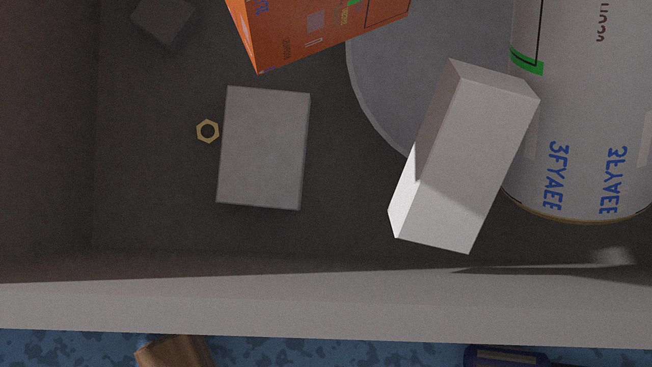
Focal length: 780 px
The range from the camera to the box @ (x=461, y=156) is 33.4 cm.
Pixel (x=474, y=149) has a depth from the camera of 33.3 cm.
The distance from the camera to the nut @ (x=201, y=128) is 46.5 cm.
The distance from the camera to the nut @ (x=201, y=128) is 46.5 cm.
